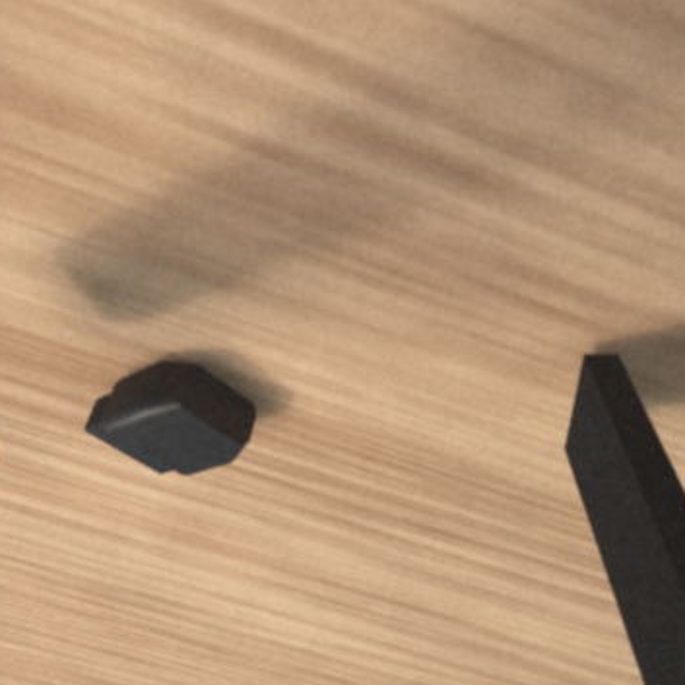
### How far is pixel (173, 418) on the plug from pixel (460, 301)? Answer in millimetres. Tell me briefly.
53 mm or so.

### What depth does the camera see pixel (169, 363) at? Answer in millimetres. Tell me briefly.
135 mm.

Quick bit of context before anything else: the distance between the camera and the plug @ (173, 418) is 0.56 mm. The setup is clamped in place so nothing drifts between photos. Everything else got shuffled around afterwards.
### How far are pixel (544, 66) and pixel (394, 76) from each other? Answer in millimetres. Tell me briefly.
16 mm

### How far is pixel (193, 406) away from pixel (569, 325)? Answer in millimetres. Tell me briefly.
~62 mm

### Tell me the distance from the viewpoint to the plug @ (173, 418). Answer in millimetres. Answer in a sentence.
Roughly 132 mm. The 0.56 mm figure must have the wrong number or unit.

